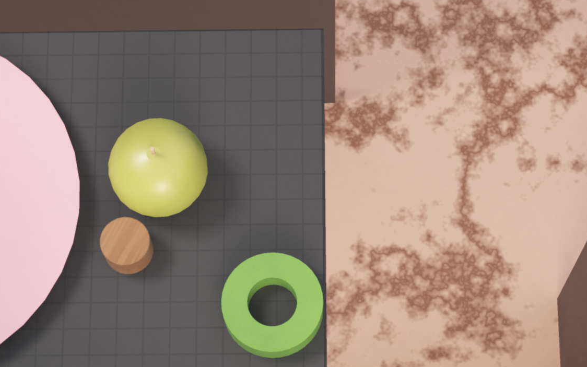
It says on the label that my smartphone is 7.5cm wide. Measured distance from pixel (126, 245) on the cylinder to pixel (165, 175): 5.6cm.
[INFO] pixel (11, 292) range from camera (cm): 114
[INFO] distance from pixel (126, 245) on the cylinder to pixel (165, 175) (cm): 5.6
